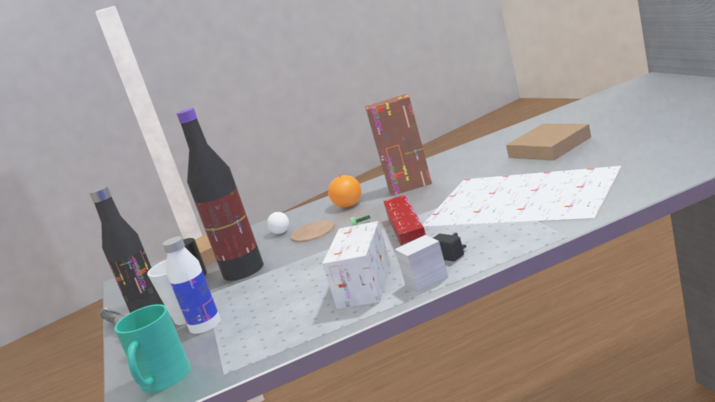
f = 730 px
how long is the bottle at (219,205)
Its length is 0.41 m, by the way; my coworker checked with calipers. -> 0.41 m.
